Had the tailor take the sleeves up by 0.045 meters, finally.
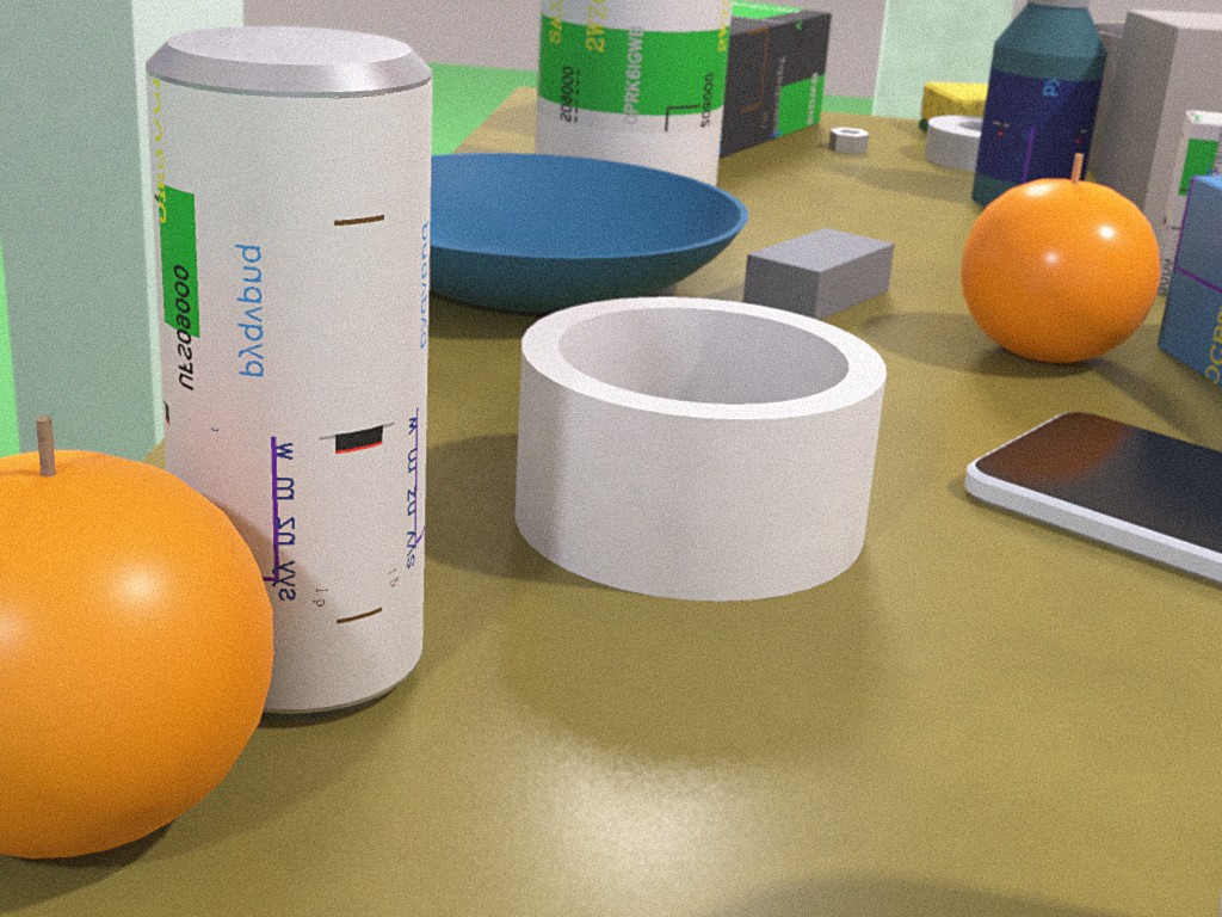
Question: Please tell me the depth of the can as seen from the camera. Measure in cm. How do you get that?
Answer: True size ~ 13.8 cm
Opposite edges: (288, 26), (288, 719)
Apparent size = 719 - 26 = 693 px
Focal length ~ 1600 px
Distance = focal length * true size / apparent size = 1600 * 13.8 / 693 = 31.9 cm
